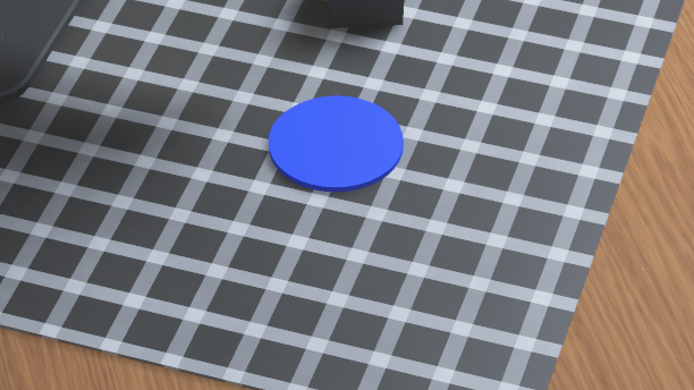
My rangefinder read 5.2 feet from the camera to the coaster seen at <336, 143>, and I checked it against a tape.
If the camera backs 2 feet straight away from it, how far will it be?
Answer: 7.2 feet.
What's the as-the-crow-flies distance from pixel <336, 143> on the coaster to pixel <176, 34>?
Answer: 0.5 feet.
